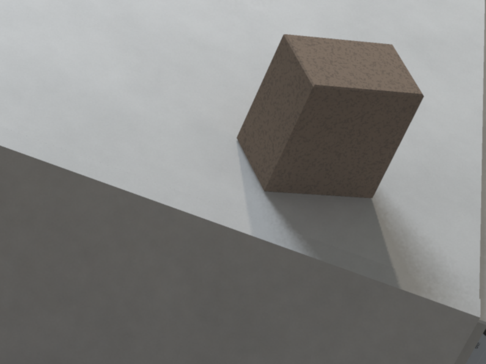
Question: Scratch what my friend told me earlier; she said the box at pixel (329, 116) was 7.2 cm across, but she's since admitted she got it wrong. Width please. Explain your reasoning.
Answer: Depth ≈ 116.8 cm
Edges: (260, 87), (397, 149)
Size in the image = √((397 − 260)² + (149 − 87)²) = 150 px
Focal length ≈ 2420 px
Real size = depth × size in the image / focal length = 116.8 × 150 / 2420 = 7.2 cm
